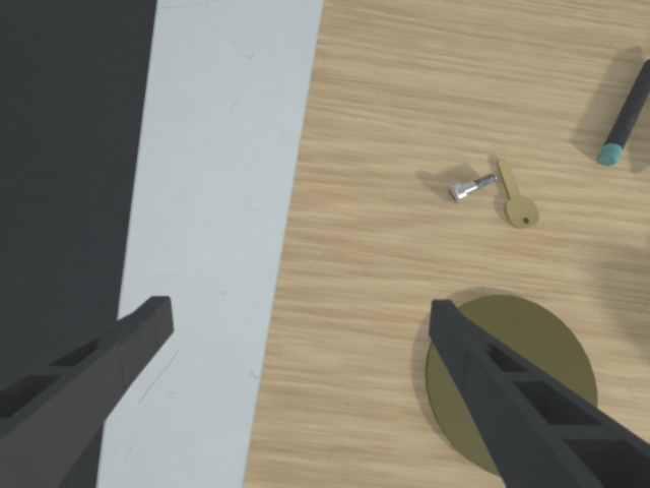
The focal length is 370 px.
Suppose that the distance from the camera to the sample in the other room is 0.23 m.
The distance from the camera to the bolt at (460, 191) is 0.213 m.
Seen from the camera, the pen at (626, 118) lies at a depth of 0.238 m.
